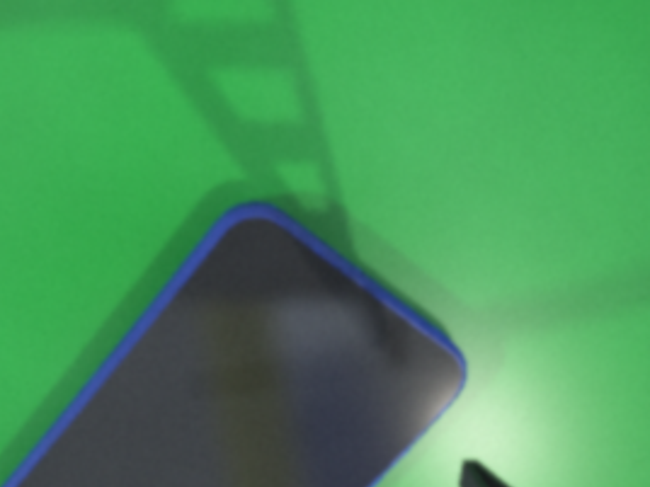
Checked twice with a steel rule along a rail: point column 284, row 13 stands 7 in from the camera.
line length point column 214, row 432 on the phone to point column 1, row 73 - 4 in
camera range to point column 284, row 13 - 7 in
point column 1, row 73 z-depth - 7 in
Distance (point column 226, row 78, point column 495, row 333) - 4 in
